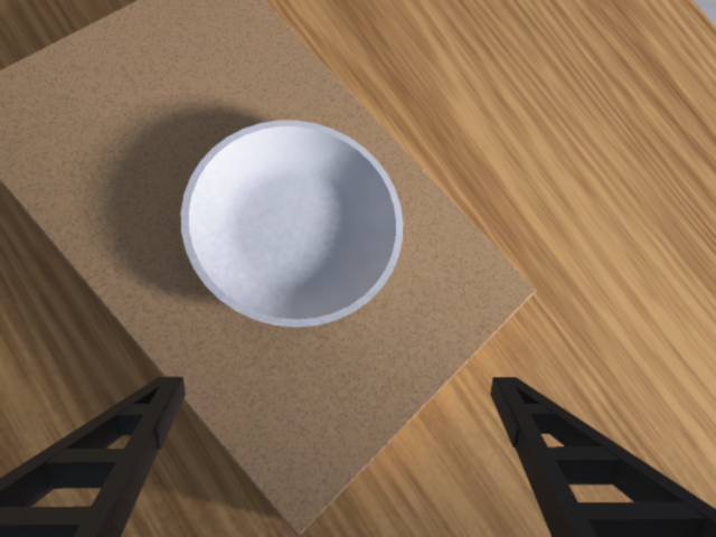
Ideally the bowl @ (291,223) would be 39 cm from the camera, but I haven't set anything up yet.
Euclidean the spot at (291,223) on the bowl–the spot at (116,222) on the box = 7.1 cm
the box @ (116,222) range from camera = 20.7 cm
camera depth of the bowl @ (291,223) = 21.7 cm
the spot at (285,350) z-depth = 20.6 cm
